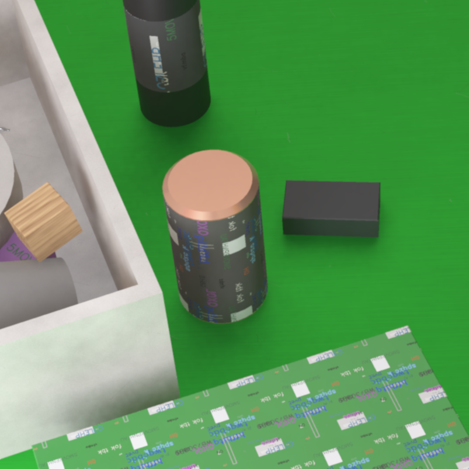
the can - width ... 2.5 inches
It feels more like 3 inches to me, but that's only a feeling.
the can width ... 2.5 inches
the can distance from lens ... 39.6 inches
